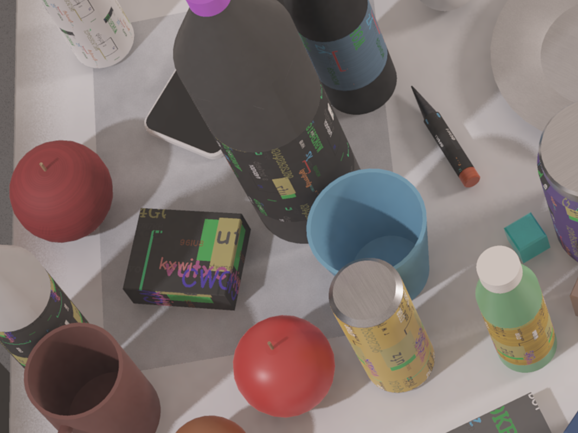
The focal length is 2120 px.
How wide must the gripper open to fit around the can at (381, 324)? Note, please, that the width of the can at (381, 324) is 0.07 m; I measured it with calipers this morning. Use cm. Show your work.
Actual span = 7.0 cm (your figure)
No estimate is needed, so the answer is 7.0 cm.
